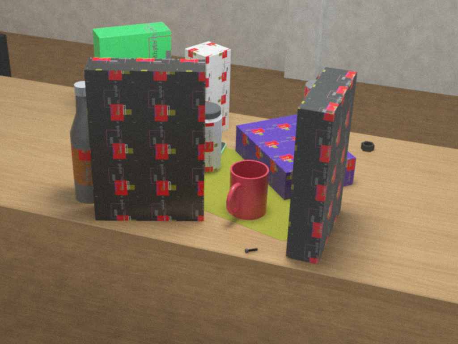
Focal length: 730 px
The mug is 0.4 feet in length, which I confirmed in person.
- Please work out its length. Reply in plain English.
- The true length of the mug, not its pixel size, is 0.4 feet.
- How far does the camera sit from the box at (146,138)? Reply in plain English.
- The camera depth at the box at (146,138) is 4.4 feet.
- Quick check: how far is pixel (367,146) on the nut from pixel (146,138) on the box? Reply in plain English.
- Measured in 3D, the distance from pixel (367,146) on the nut to pixel (146,138) on the box is 2 feet.
